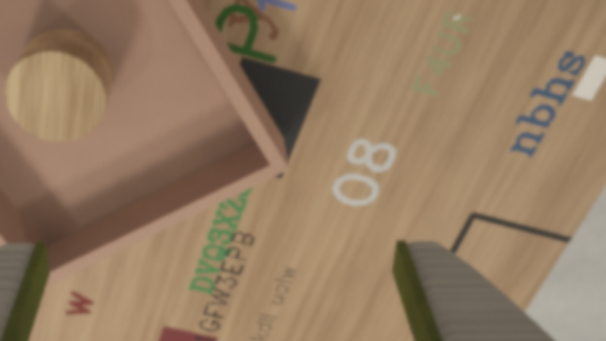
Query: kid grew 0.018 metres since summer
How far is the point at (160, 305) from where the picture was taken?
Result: It's about 0.333 metres away.
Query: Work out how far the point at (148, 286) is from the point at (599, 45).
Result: That's roughly 0.216 metres.
